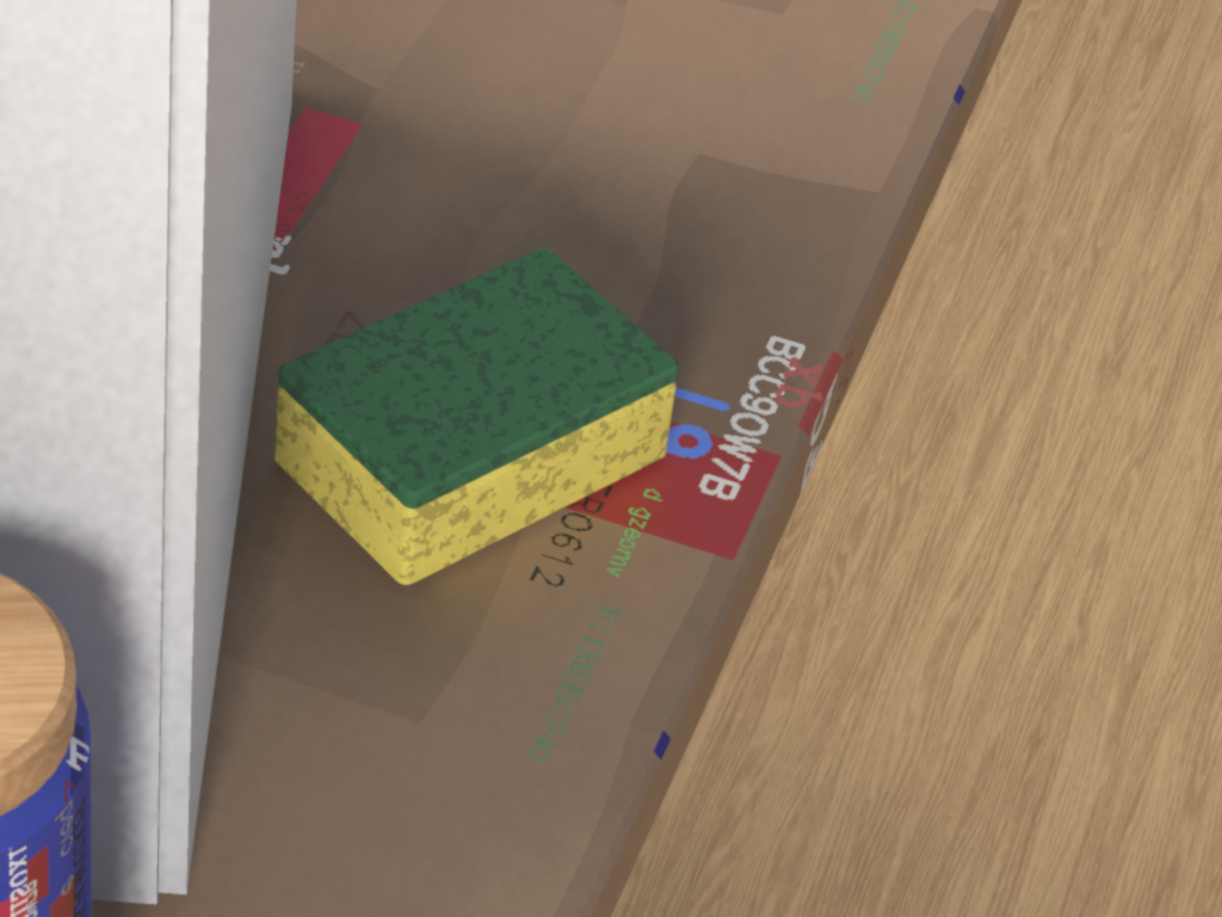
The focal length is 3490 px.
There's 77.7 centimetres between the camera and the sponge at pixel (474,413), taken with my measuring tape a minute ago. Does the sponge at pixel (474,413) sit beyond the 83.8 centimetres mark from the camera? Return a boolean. False
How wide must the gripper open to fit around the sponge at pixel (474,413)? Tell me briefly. 5.7 centimetres
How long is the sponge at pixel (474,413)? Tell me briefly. 8.4 centimetres.
